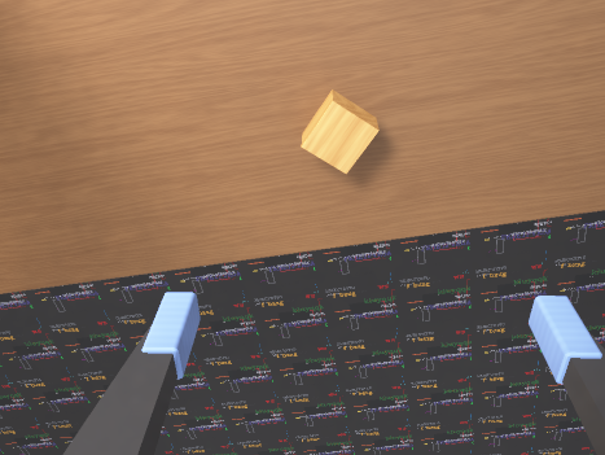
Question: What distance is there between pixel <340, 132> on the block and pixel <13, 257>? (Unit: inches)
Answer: 12.8 inches

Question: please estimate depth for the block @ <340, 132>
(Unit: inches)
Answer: 15.5 inches

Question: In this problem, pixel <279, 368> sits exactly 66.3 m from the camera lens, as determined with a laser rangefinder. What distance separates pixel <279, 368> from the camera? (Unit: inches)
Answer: It looks closer to 66.3 inches, so I'd double-check that 66.3 m.

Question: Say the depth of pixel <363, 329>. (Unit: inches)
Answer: 62.5 inches

